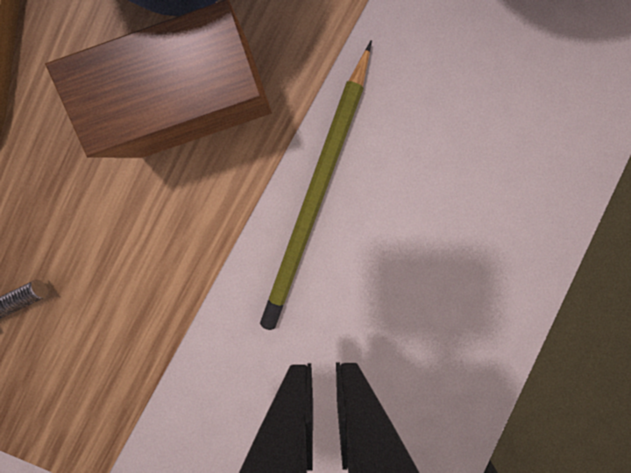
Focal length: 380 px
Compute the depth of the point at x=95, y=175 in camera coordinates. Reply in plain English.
Somewhere near 17.9 cm.

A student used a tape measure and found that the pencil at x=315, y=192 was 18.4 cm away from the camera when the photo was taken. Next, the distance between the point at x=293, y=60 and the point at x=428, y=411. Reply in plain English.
I get 20.5 cm.

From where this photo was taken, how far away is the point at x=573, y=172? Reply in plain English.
The camera is 19.5 cm from the point at x=573, y=172.

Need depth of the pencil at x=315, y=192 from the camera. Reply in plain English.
Depth: 18.4 cm.

